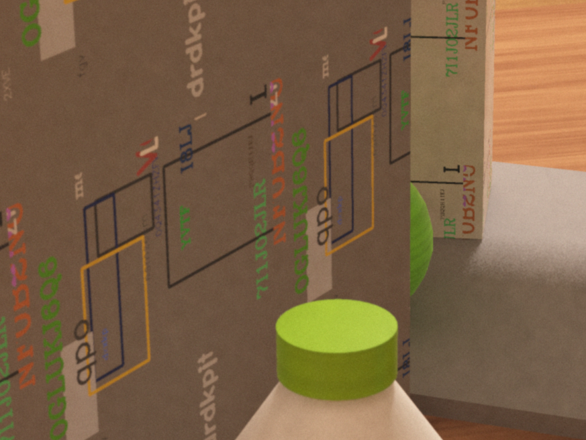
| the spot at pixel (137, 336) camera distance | 613 millimeters |
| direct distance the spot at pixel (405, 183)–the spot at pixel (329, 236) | 42 millimeters |
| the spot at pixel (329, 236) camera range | 683 millimeters |
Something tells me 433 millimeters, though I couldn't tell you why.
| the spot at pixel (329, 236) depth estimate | 683 millimeters |
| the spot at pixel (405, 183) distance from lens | 713 millimeters |
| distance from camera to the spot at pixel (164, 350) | 625 millimeters |
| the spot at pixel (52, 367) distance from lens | 585 millimeters |
